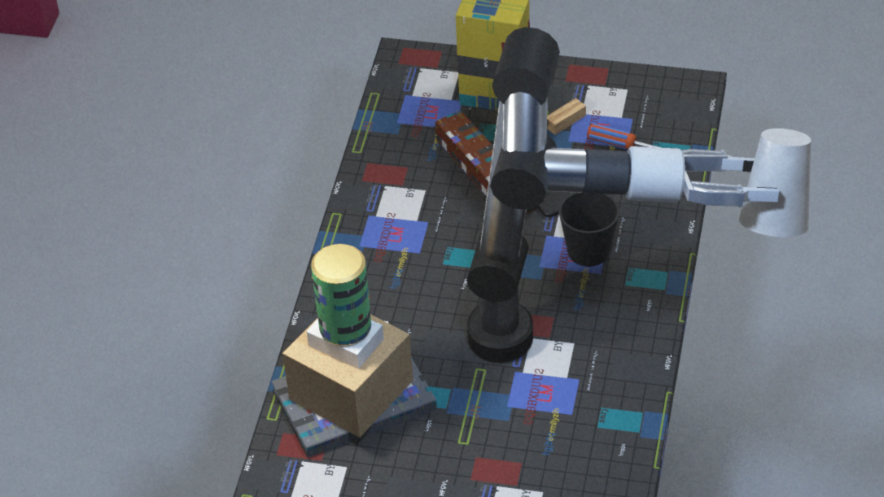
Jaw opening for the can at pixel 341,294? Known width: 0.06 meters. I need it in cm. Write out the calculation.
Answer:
Actual size ≈ 6.0 cm, as given
There's nothing to calculate: the width is 6.0 cm.
